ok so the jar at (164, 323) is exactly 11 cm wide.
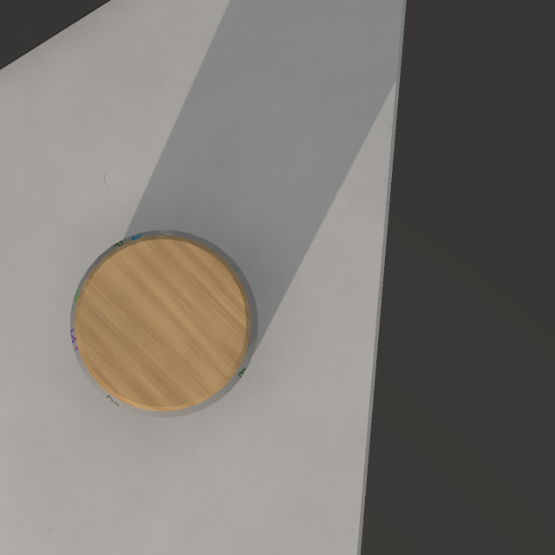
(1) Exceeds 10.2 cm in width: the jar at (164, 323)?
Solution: yes
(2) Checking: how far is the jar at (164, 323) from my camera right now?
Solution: 121.7 cm
